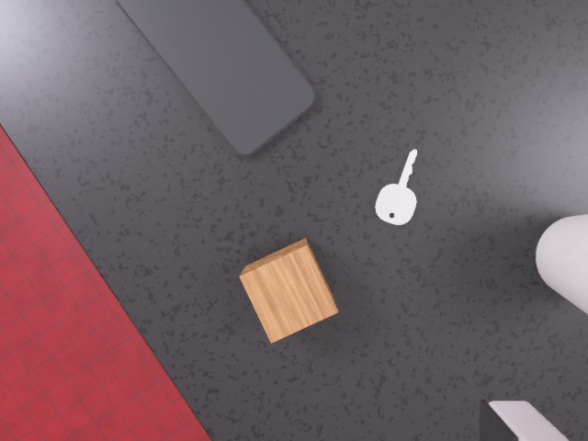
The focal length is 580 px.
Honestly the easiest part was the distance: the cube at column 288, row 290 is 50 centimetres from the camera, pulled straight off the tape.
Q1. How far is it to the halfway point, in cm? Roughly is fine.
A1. 25 centimetres

